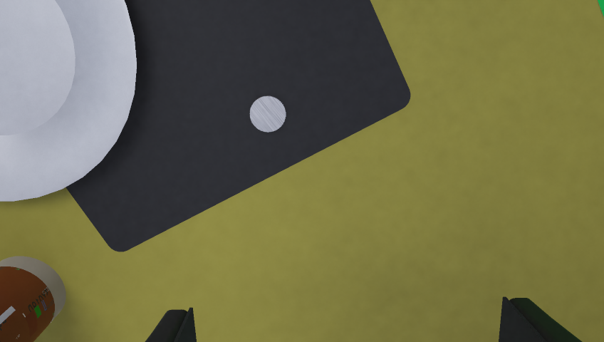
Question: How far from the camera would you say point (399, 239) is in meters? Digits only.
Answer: 0.296

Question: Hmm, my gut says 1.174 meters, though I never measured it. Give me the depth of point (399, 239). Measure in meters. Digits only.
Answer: 0.296

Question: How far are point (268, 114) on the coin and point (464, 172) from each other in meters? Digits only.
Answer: 0.142

